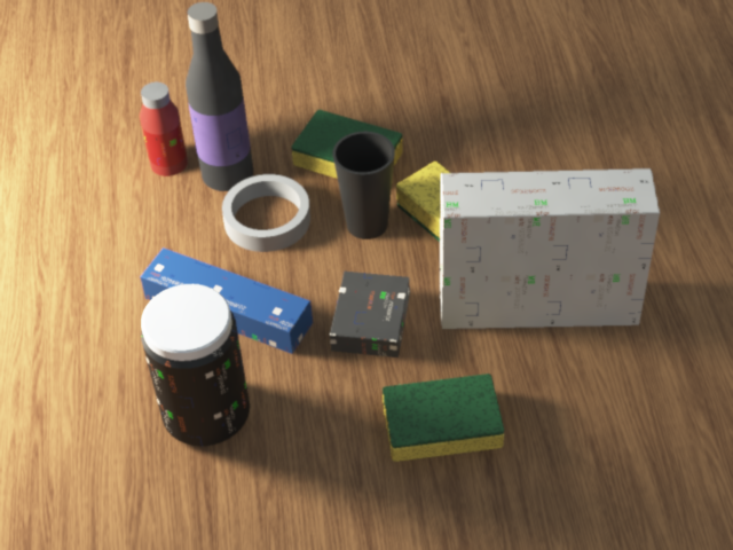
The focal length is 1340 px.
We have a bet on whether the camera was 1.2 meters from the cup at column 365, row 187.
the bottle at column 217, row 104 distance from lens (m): 1.43
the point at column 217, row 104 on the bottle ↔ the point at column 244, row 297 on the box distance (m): 0.21
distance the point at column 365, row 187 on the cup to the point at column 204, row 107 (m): 0.2
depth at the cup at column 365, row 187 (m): 1.4
